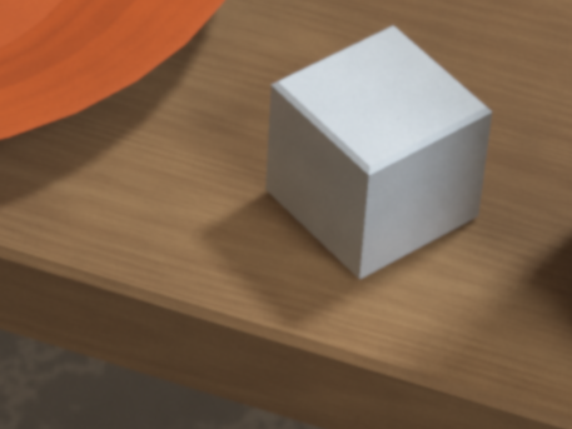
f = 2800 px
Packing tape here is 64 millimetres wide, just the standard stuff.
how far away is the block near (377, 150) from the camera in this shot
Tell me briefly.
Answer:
Somewhere near 652 millimetres.
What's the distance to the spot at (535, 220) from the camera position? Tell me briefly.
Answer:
Roughly 691 millimetres.
